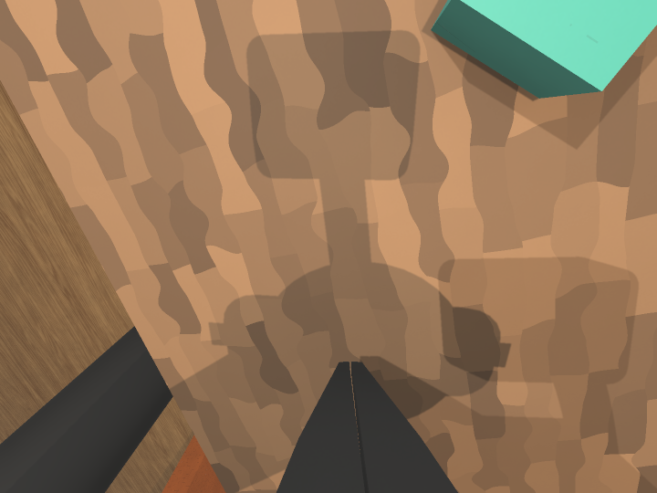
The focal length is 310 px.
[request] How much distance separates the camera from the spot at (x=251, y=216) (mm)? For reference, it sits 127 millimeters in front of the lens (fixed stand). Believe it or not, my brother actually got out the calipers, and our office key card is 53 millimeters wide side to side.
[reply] 127
